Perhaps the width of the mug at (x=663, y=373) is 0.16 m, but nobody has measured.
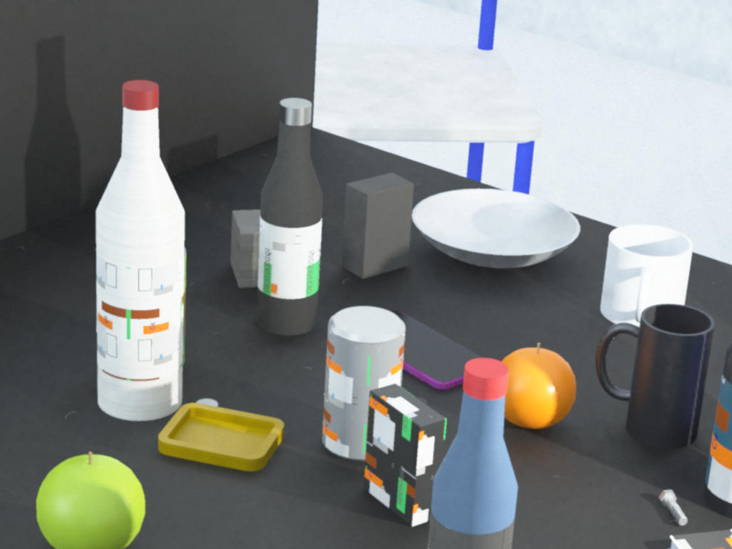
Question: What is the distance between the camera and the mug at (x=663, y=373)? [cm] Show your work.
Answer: Actual size ≈ 10.2 cm
Endpoints: (595, 364), (705, 381)
Size in pixels = sqrt((705 - 595)^2 + (381 - 364)^2) = 111 px
Focal length ≈ 1800 px
Distance from the camera = focal length * actual size / size in pixels = 1800 * 10.2 / 111 = 165.4 cm
